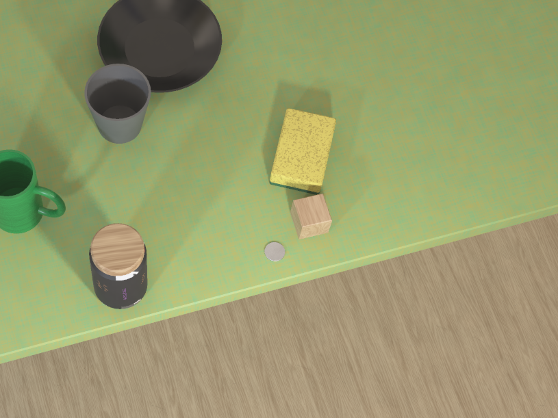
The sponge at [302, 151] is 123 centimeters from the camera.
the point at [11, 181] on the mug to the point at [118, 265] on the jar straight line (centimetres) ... 20
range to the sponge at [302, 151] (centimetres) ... 123
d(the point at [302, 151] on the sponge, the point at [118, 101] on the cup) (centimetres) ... 22
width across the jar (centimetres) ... 6
